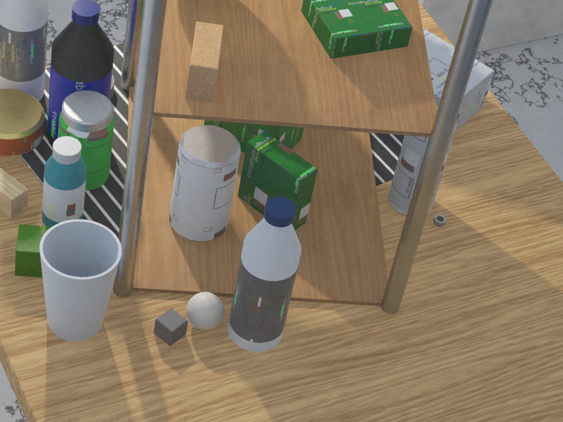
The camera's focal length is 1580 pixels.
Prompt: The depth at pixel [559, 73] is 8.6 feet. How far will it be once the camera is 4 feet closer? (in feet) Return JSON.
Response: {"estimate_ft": 4.6}

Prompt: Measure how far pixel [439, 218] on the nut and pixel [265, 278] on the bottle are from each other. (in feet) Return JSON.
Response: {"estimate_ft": 0.9}

